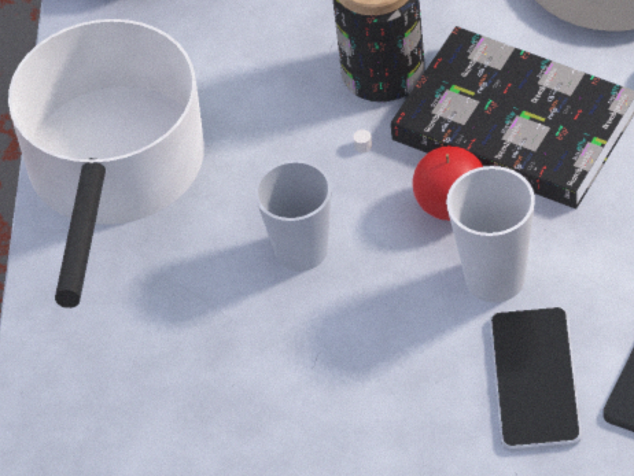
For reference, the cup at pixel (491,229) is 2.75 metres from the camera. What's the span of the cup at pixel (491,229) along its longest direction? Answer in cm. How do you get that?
Depth ≈ 275.0 cm (from the question)
Edges: (480, 298), (494, 166)
Size in the image = √((494 − 480)² + (298 − 166)²) = 133 px
Focal length ≈ 3090 px
Physical size = depth × size in the image / focal length = 275.0 × 133 / 3090 = 11.8 cm
